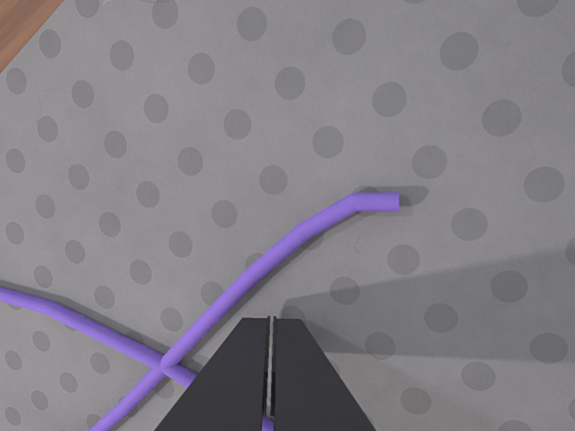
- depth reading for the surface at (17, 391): 0.169 m
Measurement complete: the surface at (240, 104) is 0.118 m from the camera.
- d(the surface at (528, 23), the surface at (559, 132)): 0.027 m
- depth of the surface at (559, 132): 0.096 m
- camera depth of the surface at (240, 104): 0.118 m
